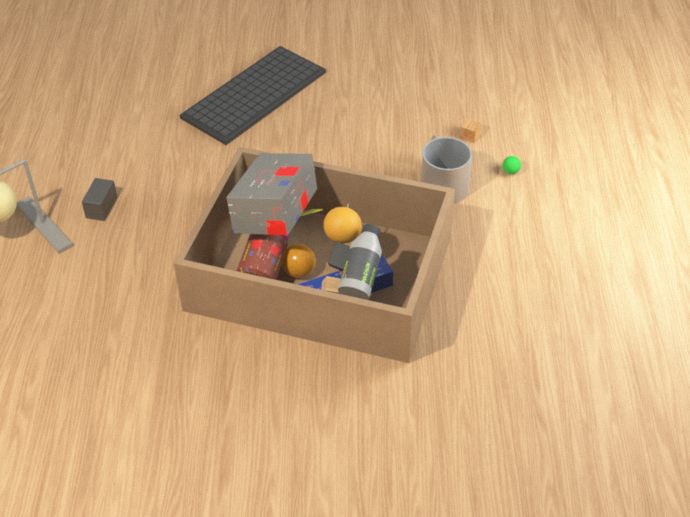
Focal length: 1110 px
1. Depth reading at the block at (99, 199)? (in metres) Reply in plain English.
It's 2.02 m away.
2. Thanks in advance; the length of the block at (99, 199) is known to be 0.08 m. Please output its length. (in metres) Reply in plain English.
It's 0.08 m, as stated.
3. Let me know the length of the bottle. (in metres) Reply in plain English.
It's 0.13 m long.
